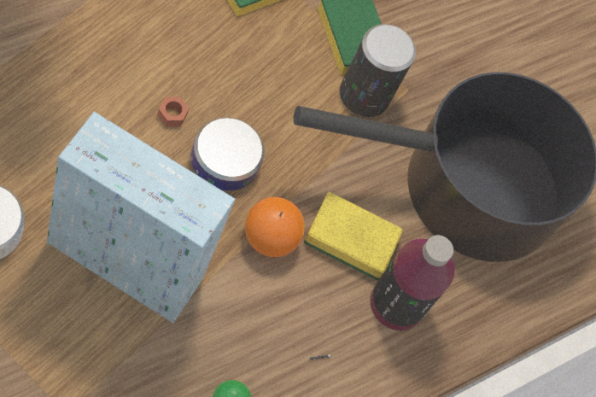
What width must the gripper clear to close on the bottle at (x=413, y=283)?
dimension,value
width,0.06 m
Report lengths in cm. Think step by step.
Actual size = 6.0 cm (from the question)
So the width is 6.0 cm.
